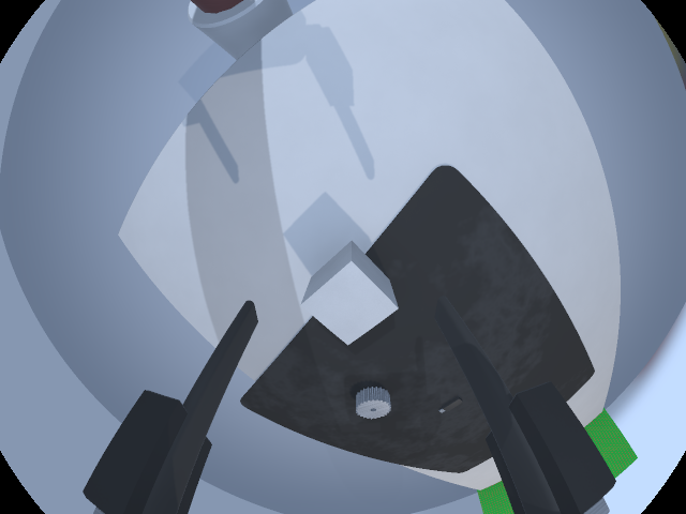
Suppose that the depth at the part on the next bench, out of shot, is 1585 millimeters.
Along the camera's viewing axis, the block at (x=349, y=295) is 163 millimeters out.
